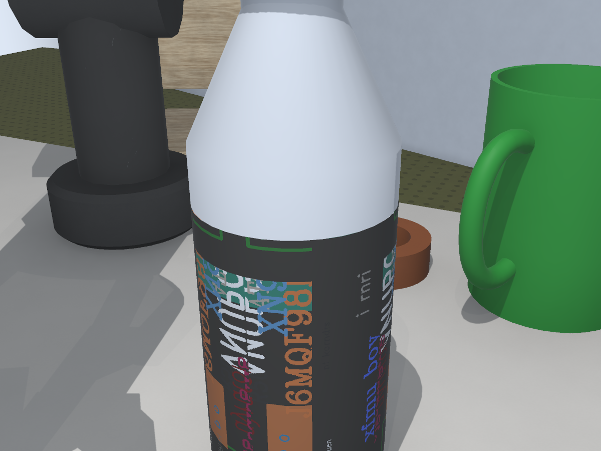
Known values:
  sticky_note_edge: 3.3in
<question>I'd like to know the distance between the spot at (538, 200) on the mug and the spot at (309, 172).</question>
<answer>6.5in.</answer>
